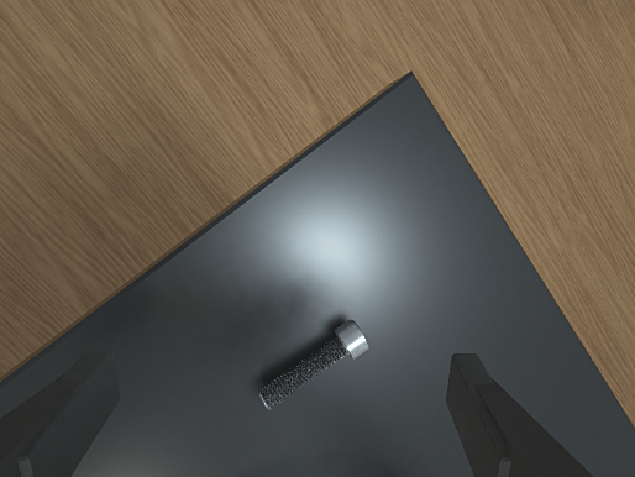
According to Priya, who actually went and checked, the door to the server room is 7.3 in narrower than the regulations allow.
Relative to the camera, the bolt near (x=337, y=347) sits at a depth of 7.5 in.
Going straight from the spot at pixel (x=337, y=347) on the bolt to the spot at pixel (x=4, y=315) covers 33.4 in.
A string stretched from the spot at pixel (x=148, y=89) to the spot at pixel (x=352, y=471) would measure 32 in.
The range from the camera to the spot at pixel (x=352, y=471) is 8.2 in.
